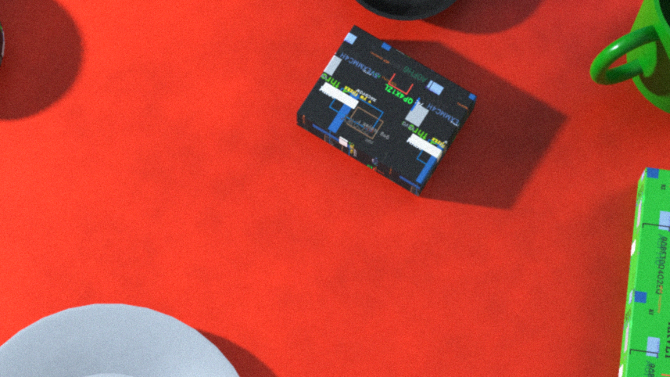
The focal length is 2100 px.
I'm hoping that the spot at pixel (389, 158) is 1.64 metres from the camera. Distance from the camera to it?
The distance from the camera to the spot at pixel (389, 158) is 1.28 metres.

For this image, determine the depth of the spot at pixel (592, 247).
The spot at pixel (592, 247) sits 1.3 metres from the camera.

